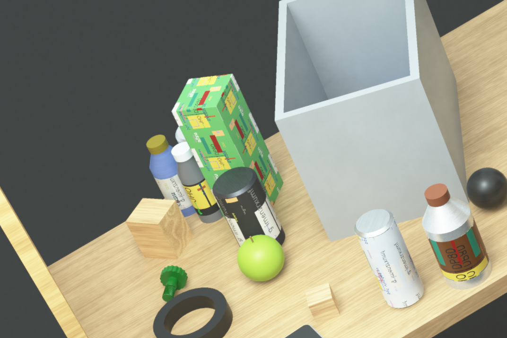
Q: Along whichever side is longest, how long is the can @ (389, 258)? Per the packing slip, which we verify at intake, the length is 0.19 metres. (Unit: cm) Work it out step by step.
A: Real size ~ 19.0 cm (as stated)
There's nothing to calculate: the length is 19.0 cm.
